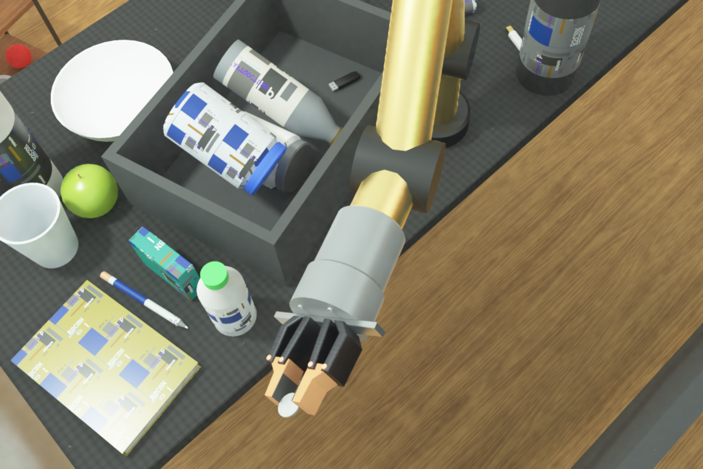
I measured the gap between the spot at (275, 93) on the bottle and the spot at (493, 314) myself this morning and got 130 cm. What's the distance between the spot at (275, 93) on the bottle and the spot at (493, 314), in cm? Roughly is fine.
130 cm
